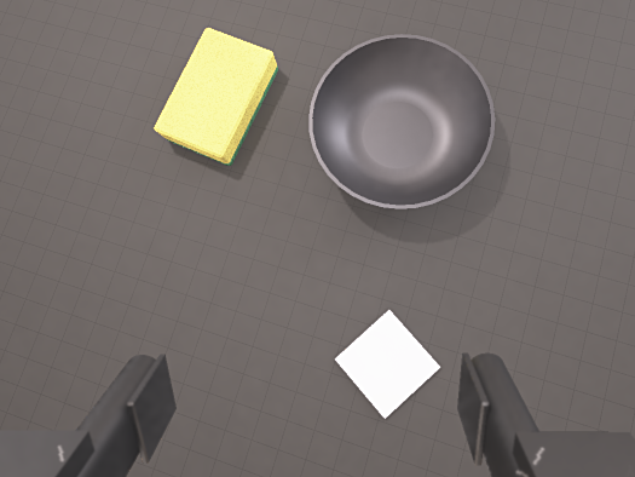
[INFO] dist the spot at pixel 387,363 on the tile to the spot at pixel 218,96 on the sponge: 27.3cm
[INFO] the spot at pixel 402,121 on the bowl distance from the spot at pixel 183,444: 33.6cm
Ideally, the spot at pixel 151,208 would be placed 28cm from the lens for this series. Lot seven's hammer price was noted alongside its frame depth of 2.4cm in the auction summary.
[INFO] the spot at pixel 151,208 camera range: 39.5cm
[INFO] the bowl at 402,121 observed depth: 37.5cm
